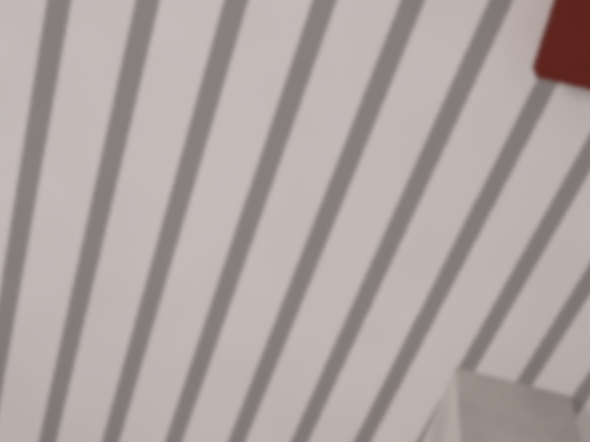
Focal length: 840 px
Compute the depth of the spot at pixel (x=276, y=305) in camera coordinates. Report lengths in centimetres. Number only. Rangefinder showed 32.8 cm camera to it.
32.8
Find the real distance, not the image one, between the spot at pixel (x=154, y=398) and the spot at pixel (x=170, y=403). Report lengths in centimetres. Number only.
0.7
